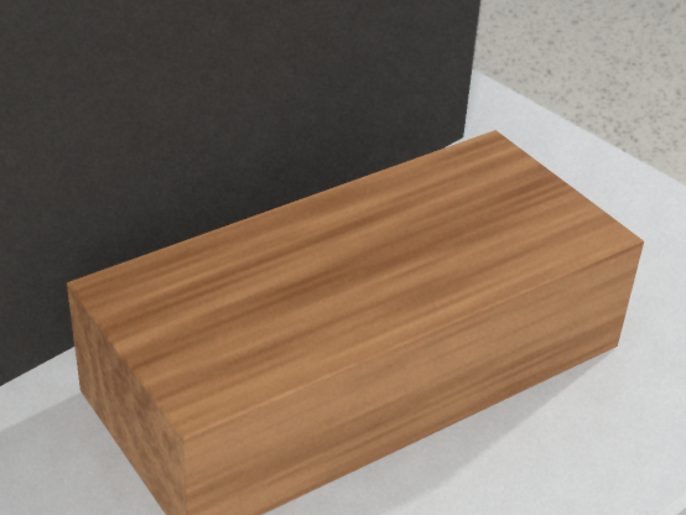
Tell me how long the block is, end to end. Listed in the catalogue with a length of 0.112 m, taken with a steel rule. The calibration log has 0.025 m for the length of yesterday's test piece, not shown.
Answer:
0.112 m.
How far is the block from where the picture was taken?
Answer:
0.234 m.
